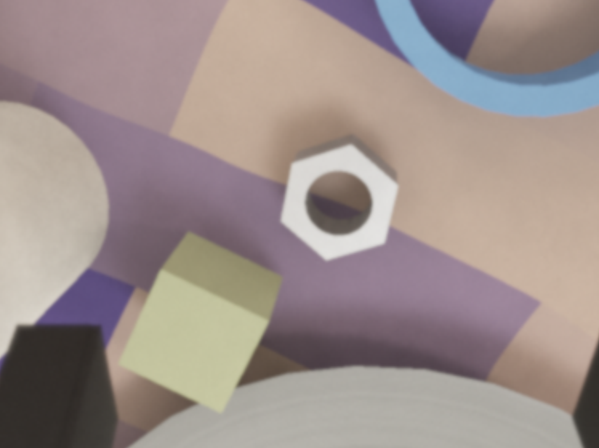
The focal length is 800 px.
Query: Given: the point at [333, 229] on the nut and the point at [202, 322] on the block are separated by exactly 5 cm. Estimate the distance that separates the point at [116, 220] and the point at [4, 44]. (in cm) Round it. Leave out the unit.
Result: 7
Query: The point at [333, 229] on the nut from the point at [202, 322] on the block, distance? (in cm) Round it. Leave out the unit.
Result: 5
